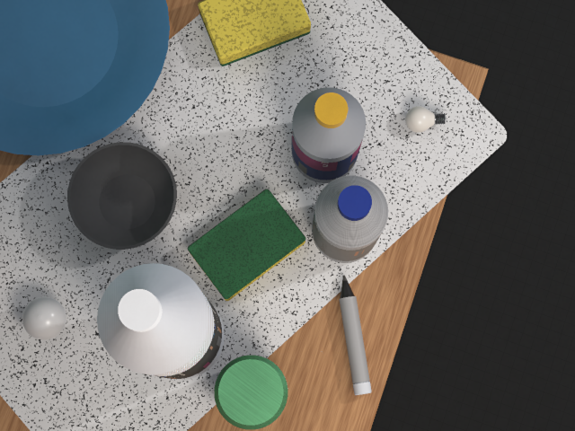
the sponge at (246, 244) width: 2.7 inches
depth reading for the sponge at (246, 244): 41.3 inches
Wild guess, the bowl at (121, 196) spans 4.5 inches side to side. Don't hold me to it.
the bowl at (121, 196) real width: 4.3 inches
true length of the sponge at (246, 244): 4 inches
